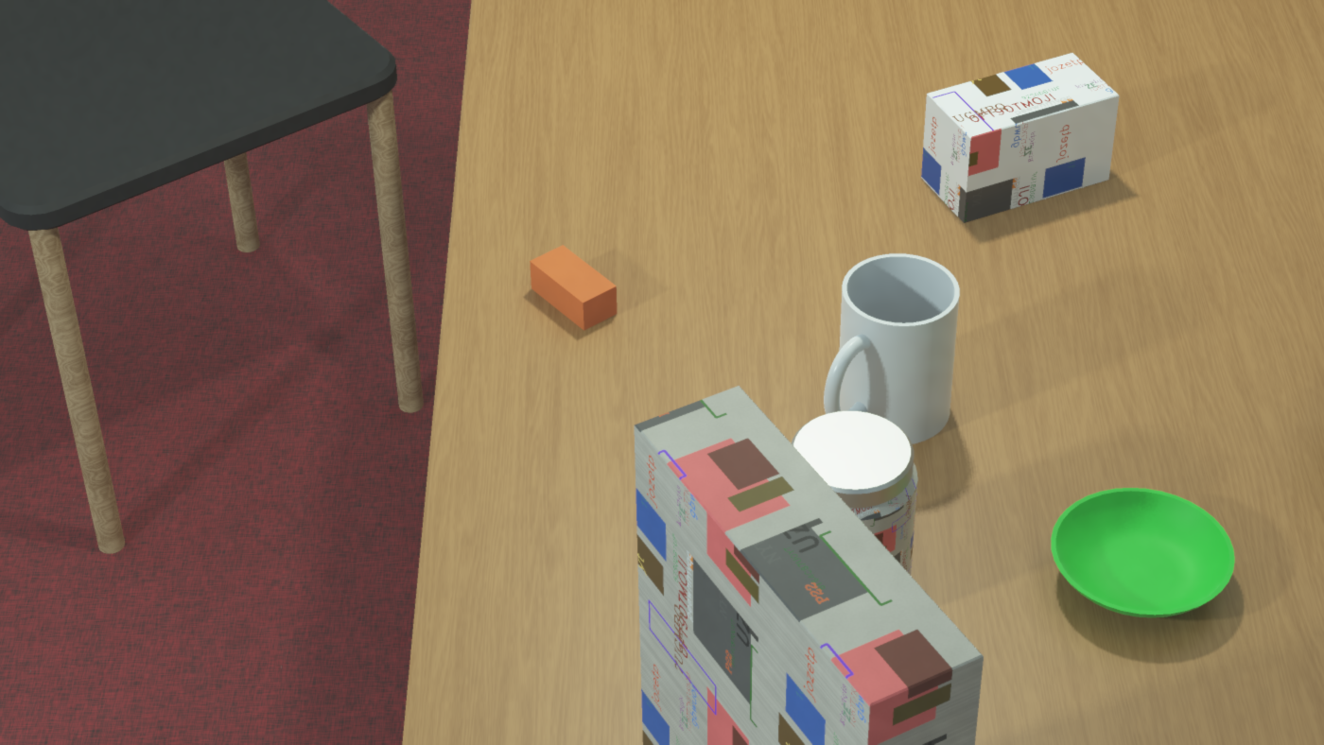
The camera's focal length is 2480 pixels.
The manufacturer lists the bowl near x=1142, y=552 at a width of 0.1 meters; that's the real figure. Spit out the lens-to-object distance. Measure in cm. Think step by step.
Physical span = 10.0 cm (from the question)
Edge pixels: (1051, 537), (1233, 568)
Span in the image = √((1233 − 1051)² + (568 − 537)²) = 185 px
Depth = focal length × physical span ÷ span in the image = 2480 × 10.0 ÷ 185 = 134.1 cm
